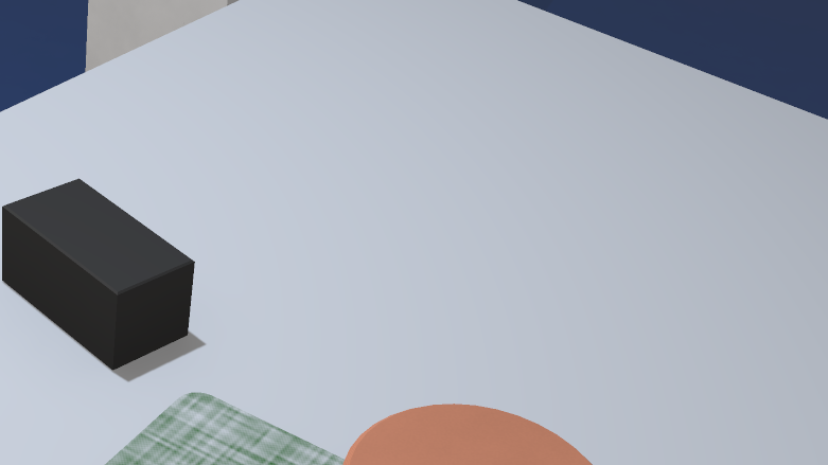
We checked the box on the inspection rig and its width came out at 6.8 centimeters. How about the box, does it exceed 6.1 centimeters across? Yes
